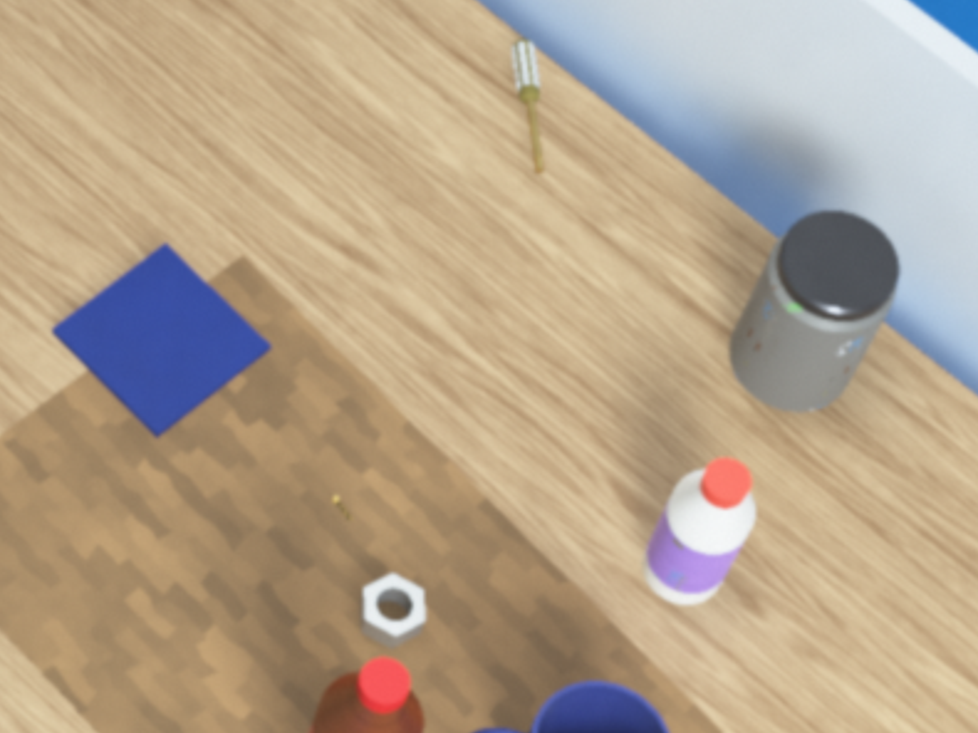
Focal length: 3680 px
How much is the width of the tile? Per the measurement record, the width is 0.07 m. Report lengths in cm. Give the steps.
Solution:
True size ≈ 7.0 cm (from the question)
No estimate is needed, so the answer is 7.0 cm.
